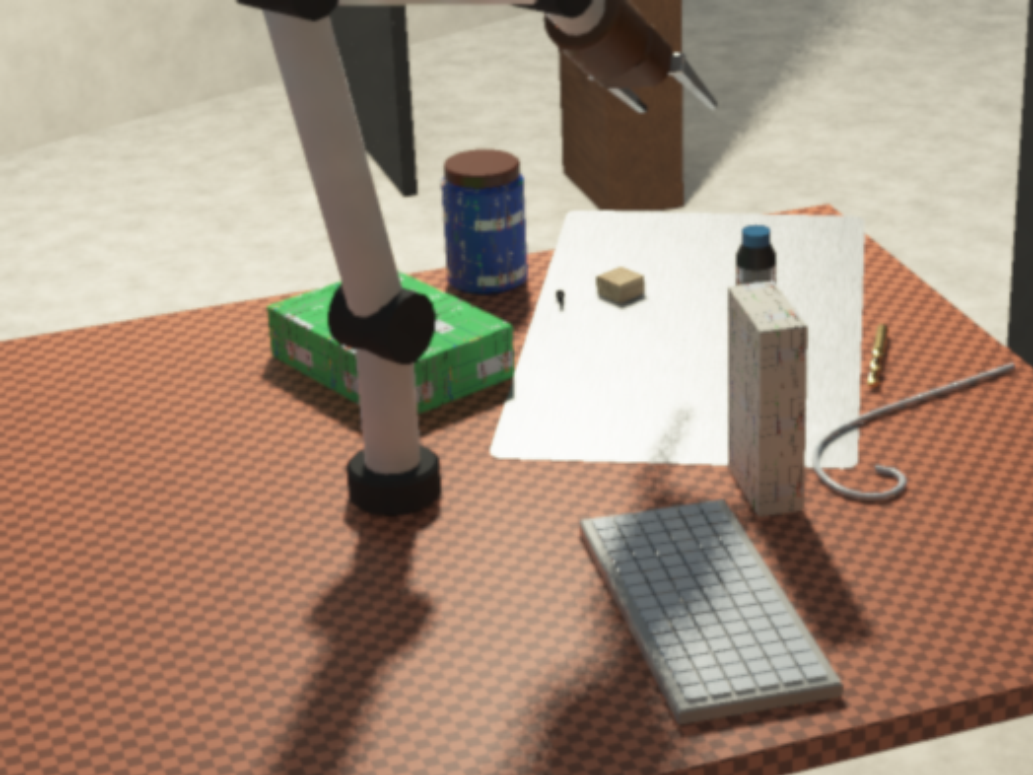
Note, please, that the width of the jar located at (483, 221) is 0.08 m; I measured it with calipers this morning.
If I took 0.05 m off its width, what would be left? 0.03 m
